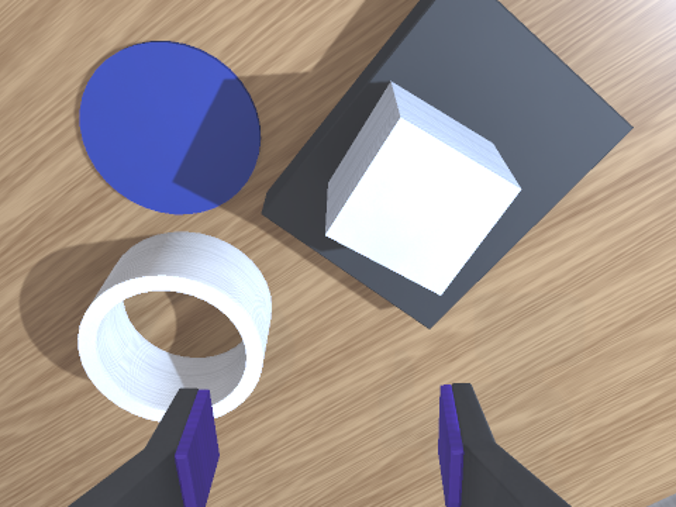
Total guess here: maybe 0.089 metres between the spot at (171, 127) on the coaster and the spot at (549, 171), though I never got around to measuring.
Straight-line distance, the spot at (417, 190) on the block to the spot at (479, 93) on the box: 0.069 metres.
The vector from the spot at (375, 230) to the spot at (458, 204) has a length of 0.035 metres.
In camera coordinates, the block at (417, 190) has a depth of 0.258 metres.
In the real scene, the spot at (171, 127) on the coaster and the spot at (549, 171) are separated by 0.186 metres, point to point.
